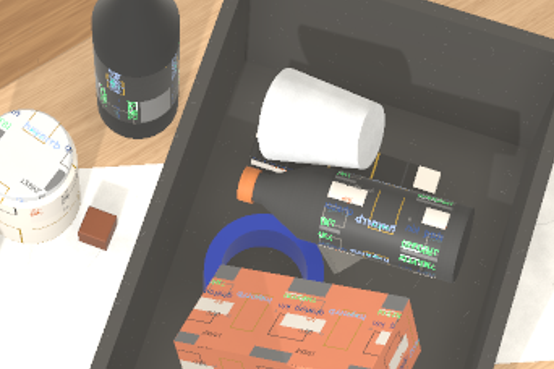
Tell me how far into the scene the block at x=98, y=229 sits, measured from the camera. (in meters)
The block at x=98, y=229 sits about 1.98 meters away.

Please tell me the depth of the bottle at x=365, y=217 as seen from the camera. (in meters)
The camera is 1.84 meters from the bottle at x=365, y=217.

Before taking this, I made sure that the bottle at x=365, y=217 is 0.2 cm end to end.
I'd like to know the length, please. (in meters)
0.2 cm can't be right. It looks like about 0.2 meters.

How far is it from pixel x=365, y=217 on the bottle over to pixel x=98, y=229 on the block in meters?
I'd say 0.27 meters.

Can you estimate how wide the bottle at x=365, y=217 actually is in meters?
I'd estimate 0.07 meters.

